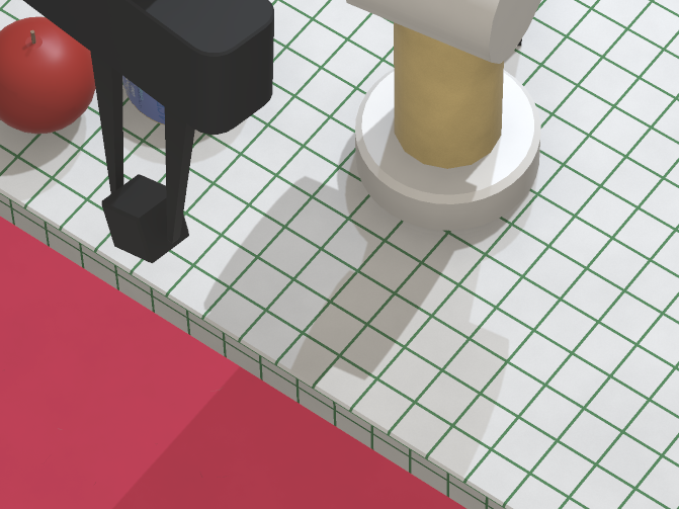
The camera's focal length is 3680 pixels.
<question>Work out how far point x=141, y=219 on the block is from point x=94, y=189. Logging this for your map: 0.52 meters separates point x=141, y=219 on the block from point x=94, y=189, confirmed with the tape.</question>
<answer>0.52 meters</answer>
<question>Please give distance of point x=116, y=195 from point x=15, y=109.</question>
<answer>Roughly 0.49 meters</answer>
